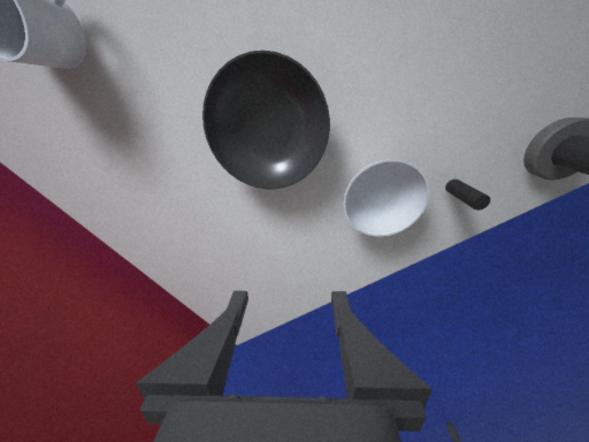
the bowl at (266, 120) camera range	35.3 centimeters
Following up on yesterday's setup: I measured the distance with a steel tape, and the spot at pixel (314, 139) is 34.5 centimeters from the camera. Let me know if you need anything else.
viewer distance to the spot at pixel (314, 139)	34.5 centimeters
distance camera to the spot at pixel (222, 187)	41.3 centimeters
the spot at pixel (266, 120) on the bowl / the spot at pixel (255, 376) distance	233.1 centimeters
